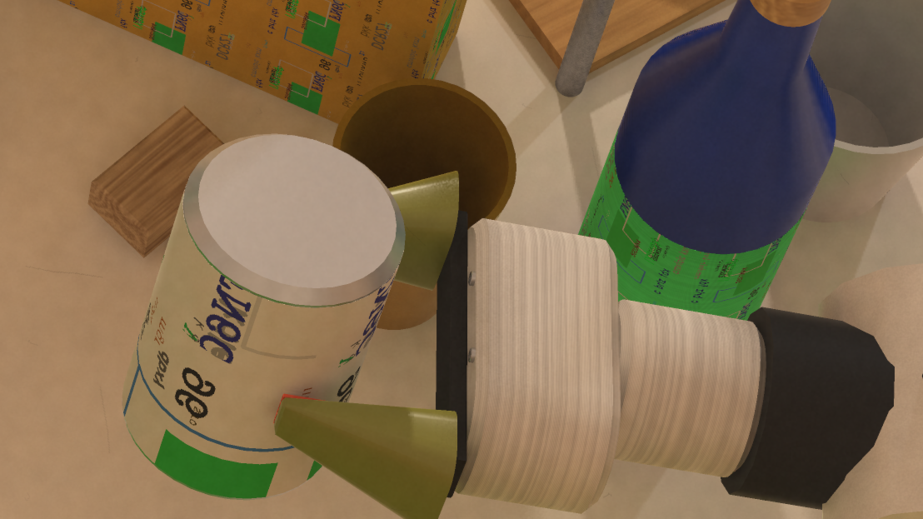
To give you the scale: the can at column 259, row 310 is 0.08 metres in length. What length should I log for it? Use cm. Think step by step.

Physical size ~ 8.0 cm (from the question)
Answer: 8.0 cm
